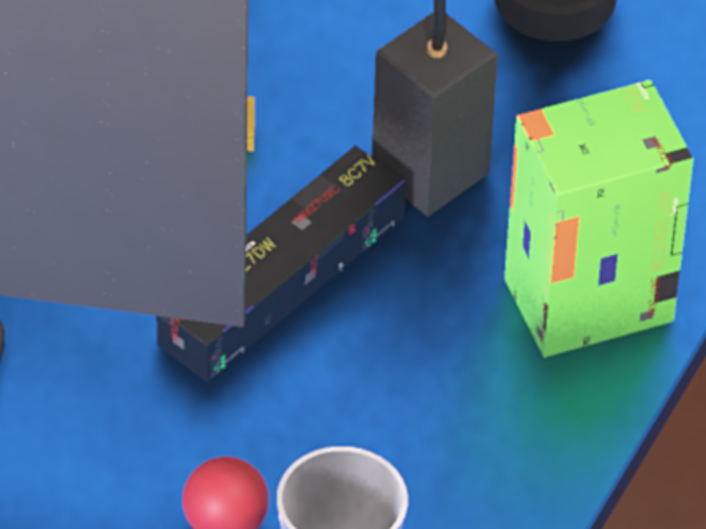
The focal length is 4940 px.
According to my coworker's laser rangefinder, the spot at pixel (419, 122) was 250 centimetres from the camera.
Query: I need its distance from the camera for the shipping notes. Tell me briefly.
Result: Depth: 250 centimetres.
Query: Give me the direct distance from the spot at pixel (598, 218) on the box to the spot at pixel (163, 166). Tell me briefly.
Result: I get 25 centimetres.
